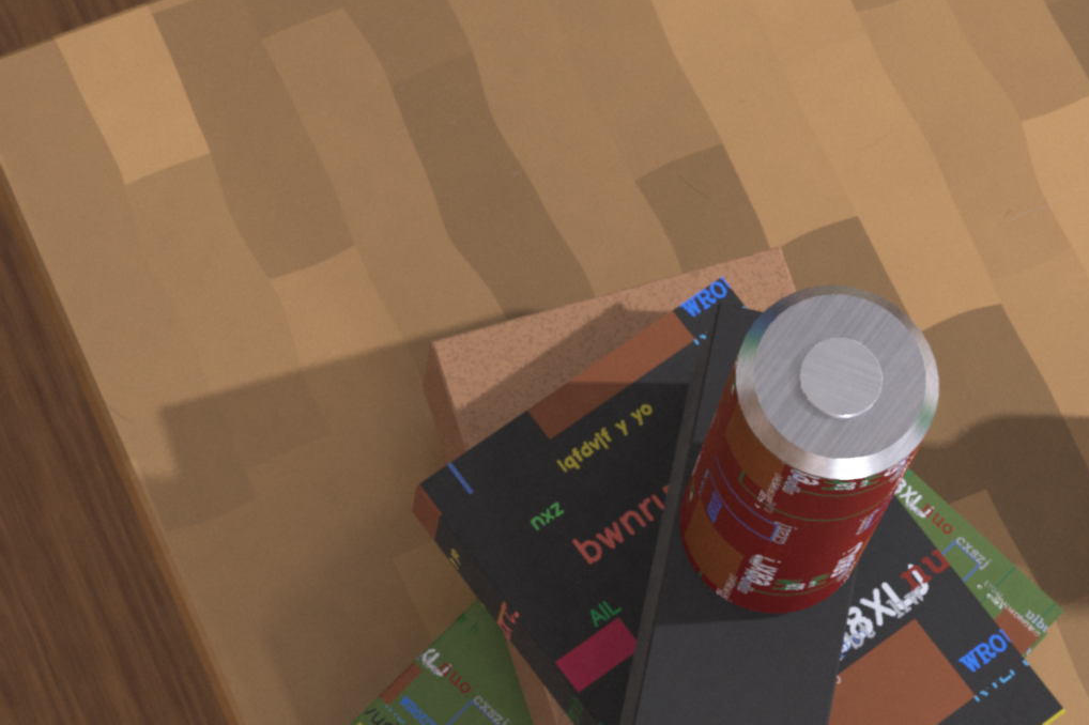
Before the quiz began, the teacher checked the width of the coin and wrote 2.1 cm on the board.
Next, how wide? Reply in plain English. 2.1 cm
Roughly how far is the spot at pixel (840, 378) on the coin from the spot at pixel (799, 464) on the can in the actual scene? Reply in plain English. I get 2.5 cm.
